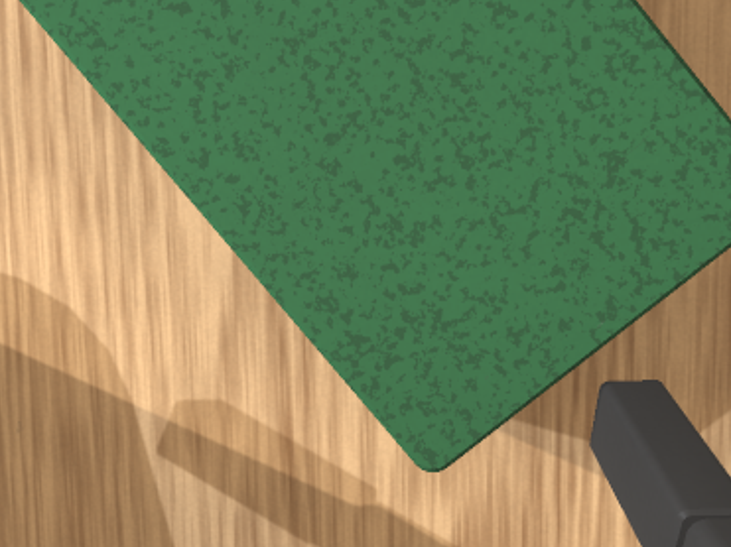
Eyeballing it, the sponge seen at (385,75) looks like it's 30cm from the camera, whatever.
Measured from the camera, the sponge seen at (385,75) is 10.2cm away.
